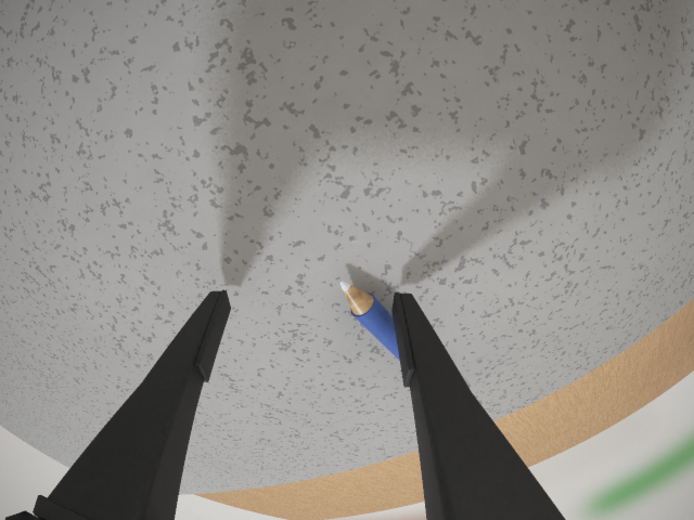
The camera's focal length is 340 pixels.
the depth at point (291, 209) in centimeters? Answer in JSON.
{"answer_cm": 10.6}
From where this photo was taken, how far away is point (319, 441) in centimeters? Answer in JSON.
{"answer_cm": 21.6}
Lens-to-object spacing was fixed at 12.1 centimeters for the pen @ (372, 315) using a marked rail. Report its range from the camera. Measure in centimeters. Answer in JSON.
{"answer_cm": 12.1}
